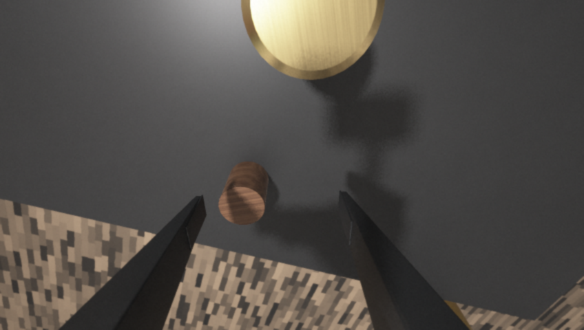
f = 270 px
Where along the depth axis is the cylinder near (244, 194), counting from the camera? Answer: Around 0.23 m.
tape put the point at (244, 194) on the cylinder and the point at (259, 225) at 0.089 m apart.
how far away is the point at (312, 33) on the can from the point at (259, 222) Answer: Around 0.237 m.
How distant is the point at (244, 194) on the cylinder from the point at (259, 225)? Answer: 0.089 m.
